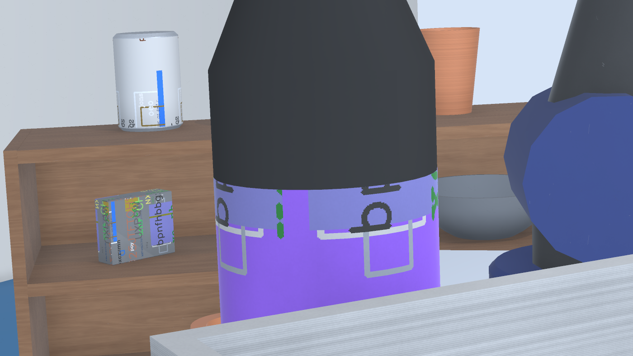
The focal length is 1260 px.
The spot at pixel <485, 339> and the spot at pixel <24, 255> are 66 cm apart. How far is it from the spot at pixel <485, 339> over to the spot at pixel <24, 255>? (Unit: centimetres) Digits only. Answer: 66
